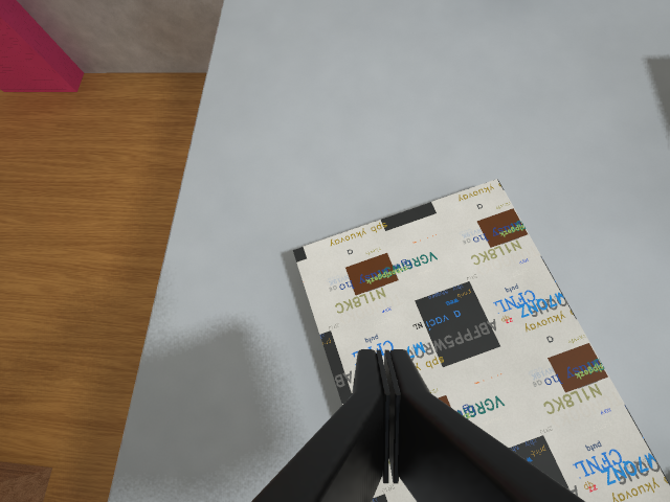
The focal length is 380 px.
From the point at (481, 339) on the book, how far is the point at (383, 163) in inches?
4.8 in
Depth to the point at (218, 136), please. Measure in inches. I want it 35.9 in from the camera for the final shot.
10.2 in
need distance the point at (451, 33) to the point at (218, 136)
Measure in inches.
7.2 in
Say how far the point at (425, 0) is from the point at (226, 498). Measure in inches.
13.7 in
